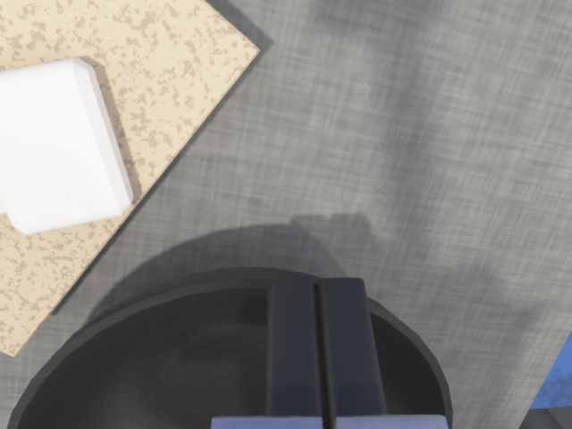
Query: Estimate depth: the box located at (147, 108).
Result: Around 14.1cm.
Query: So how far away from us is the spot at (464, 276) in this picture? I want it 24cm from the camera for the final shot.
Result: About 22.2cm.
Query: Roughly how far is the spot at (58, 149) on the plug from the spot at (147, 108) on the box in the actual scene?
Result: ~2.7cm
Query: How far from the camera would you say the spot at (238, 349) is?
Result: 21.3cm, roughly.
